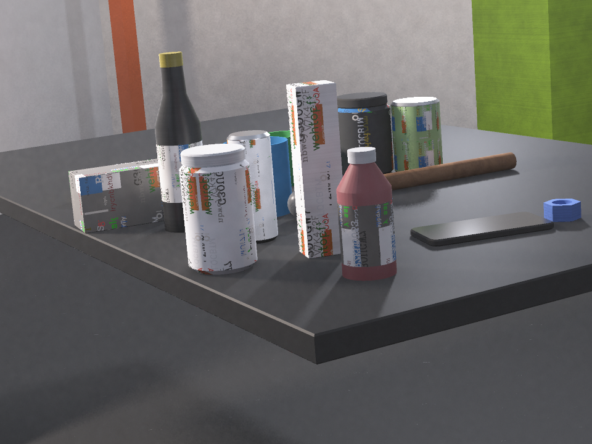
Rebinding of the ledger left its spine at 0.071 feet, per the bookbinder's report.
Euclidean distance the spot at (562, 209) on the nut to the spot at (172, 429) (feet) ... 4.9
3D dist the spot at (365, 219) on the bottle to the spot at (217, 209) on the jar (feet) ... 0.6
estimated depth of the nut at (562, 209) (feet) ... 4.9
